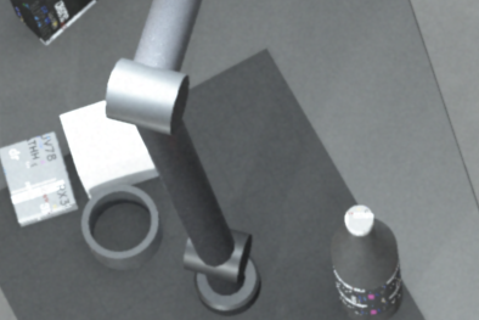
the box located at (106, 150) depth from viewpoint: 330 centimetres.
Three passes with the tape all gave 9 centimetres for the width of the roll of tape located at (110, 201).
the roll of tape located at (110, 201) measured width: 9 centimetres.
